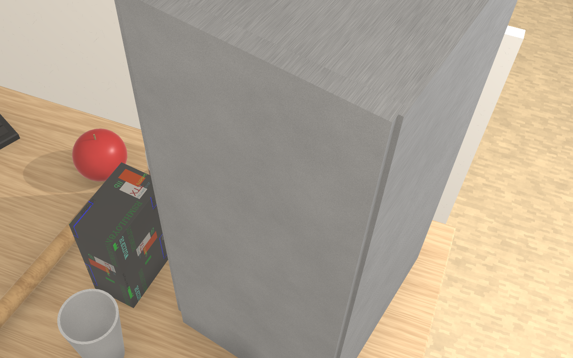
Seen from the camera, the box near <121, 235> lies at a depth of 0.766m.
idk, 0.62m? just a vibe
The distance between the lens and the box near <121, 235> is 0.766m.
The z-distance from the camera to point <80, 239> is 0.79m.
